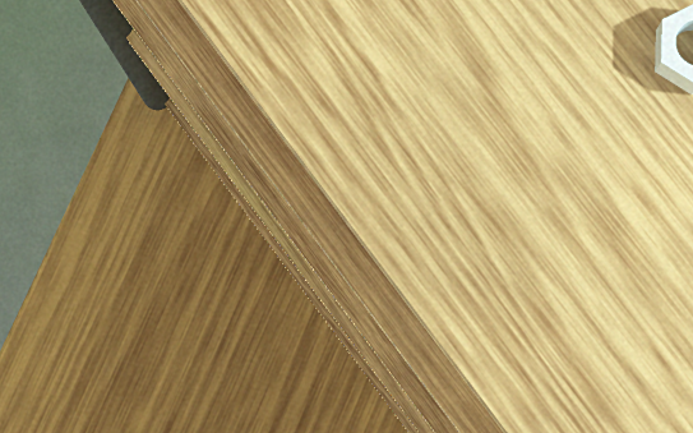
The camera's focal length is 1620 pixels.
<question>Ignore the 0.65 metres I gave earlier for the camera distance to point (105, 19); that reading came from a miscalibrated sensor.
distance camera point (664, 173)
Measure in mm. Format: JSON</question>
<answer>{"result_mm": 342}</answer>
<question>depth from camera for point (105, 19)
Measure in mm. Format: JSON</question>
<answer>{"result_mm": 753}</answer>
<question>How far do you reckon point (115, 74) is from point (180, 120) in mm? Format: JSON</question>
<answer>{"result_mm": 873}</answer>
